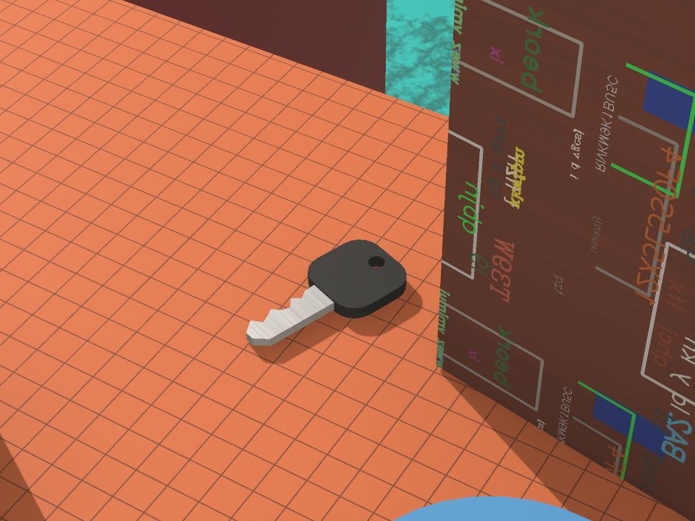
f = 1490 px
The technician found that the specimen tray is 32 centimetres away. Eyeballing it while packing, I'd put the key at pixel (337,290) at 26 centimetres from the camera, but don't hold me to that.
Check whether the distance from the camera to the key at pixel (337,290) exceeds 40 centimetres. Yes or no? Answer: No.
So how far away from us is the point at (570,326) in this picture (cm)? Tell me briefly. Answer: Approximately 29 centimetres.
